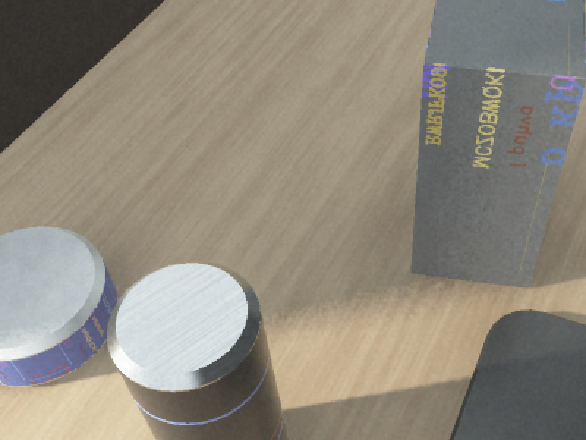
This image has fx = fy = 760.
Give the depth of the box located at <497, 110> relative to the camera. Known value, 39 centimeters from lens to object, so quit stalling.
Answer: 39 centimeters
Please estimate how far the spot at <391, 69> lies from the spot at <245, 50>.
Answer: Around 13.4 centimeters
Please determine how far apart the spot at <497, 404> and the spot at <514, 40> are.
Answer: Around 20.7 centimeters
